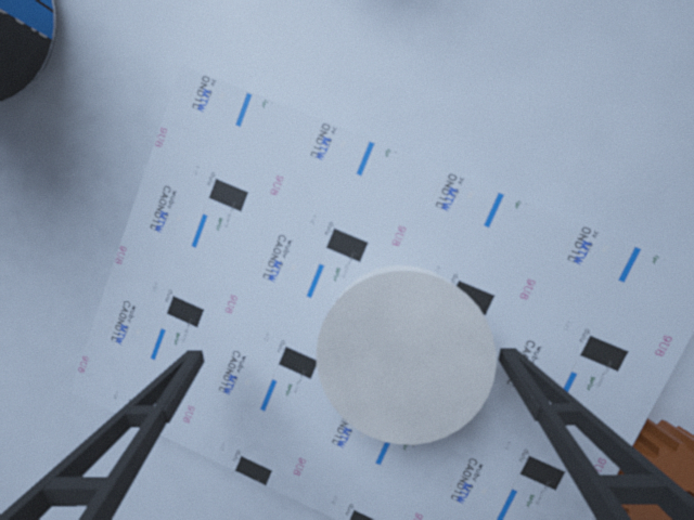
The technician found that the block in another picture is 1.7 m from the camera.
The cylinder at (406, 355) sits 0.12 m from the camera.
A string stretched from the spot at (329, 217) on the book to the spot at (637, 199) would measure 0.12 m.
